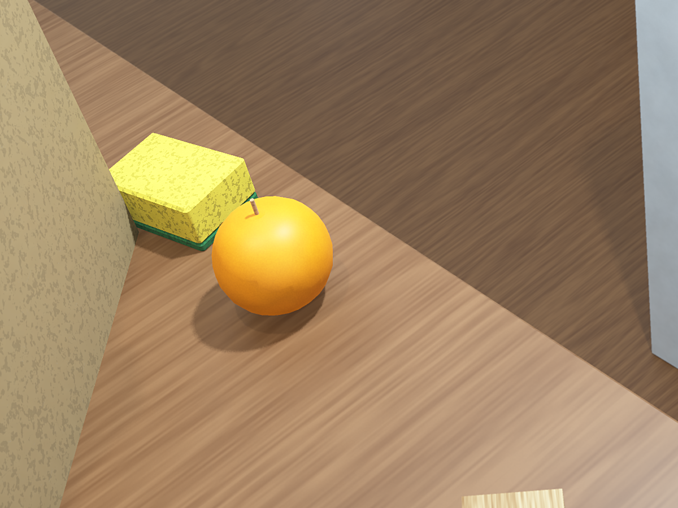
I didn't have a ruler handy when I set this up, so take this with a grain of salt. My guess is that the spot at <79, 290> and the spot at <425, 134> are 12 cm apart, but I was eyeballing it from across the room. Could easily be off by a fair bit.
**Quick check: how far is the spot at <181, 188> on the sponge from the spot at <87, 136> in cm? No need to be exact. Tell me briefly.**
Just about 7 cm.

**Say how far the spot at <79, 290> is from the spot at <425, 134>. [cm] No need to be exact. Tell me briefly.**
Looks like 158 cm.

